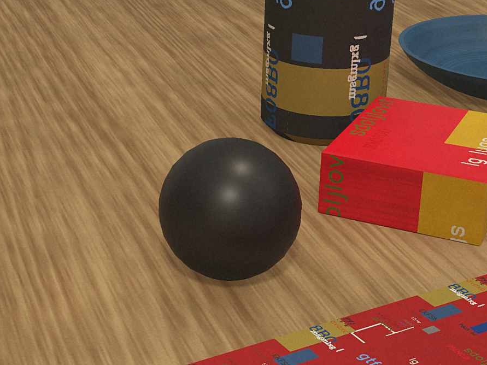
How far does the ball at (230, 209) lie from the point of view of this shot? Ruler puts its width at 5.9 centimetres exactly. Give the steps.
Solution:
Physical span = 5.9 cm, as given
Opposite edges: (179, 158), (280, 259)
Span in pixels = sqrt((280 - 179)^2 + (259 - 158)^2) = 143 px
Focal length: about 1140 px
Depth = focal length * physical span / span in pixels = 1140 * 5.9 / 143 = 47.0 cm
